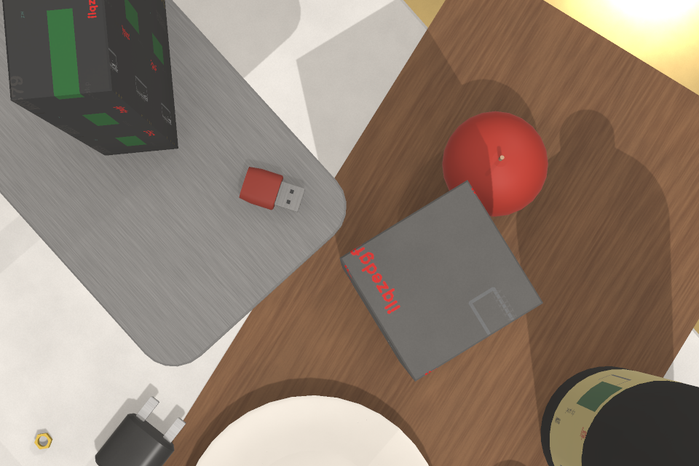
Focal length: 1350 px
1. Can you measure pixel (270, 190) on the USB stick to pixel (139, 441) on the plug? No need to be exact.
About 27 centimetres apart.
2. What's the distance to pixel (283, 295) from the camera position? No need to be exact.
About 88 centimetres from the camera.
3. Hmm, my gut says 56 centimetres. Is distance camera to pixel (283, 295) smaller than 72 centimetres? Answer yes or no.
No.
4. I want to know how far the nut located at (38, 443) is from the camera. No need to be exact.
The camera is 87 centimetres from the nut located at (38, 443).
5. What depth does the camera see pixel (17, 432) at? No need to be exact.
About 88 centimetres from the camera.
